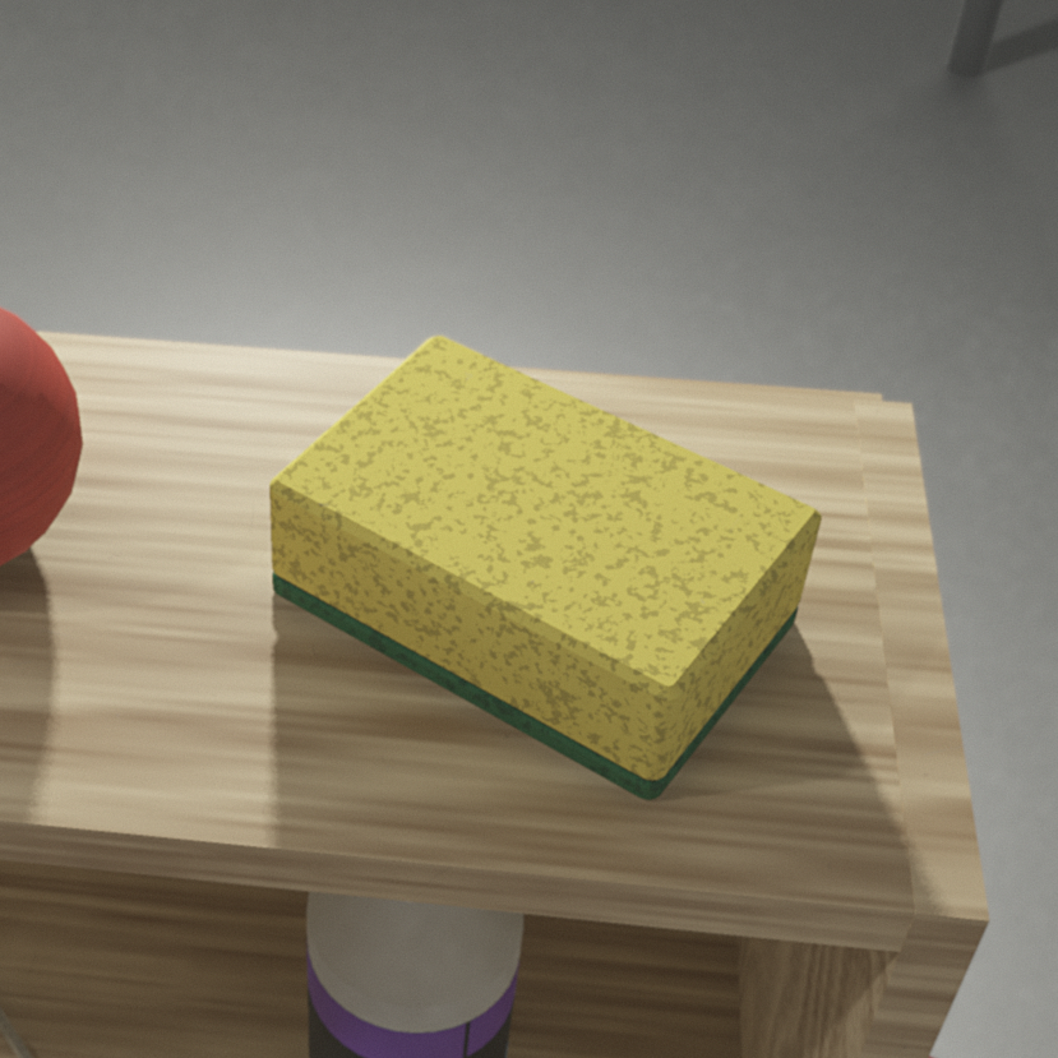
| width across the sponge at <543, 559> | 75mm |
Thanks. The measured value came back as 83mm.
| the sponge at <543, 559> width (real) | 83mm |
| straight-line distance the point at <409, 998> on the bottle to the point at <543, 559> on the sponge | 171mm |
